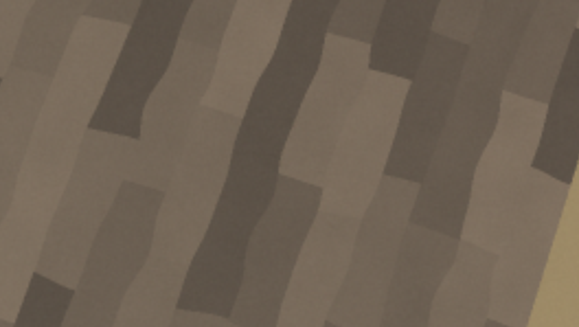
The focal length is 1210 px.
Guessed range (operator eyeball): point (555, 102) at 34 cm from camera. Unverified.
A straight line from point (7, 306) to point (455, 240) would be 16.3 cm long.
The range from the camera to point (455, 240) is 44.5 cm.
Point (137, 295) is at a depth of 44.4 cm.
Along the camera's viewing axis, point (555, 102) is 45.7 cm out.
